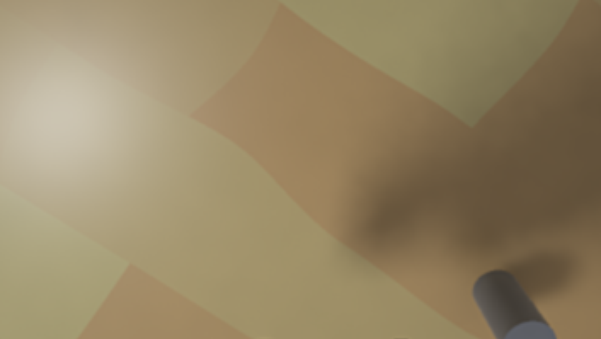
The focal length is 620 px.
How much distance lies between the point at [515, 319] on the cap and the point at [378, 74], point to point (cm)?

It's about 7.2 cm.

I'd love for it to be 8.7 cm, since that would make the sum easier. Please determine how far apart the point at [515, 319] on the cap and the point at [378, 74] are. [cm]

I get 7.2 cm.

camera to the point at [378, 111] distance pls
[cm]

The depth is 16.7 cm.

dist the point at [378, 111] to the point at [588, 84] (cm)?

Straight line: 5.5 cm.

